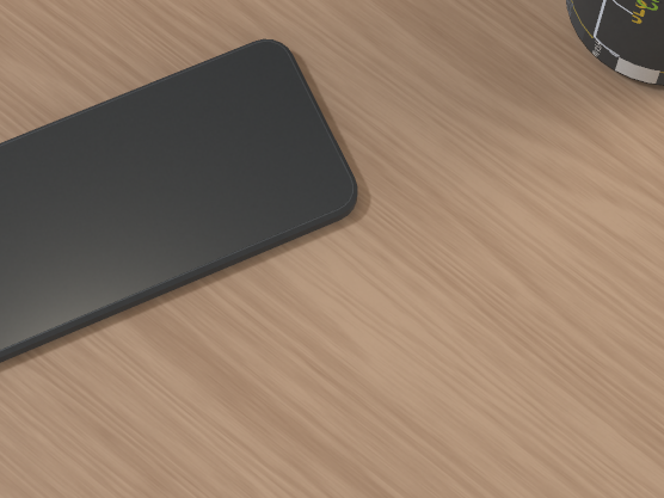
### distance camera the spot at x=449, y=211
Around 75.2 cm.

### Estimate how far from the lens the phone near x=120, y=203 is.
Around 74.2 cm.

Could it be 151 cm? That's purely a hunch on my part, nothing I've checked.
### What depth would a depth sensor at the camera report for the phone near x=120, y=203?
Around 74.2 cm.

